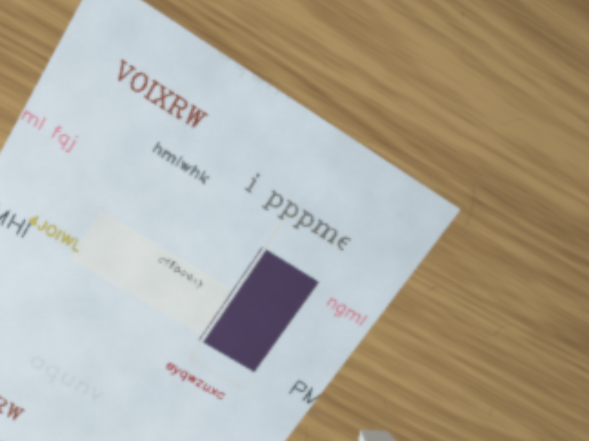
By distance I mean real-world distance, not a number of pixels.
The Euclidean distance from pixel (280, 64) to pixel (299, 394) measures 0.177 m.
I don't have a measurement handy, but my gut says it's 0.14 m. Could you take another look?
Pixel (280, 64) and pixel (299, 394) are 0.177 m apart.
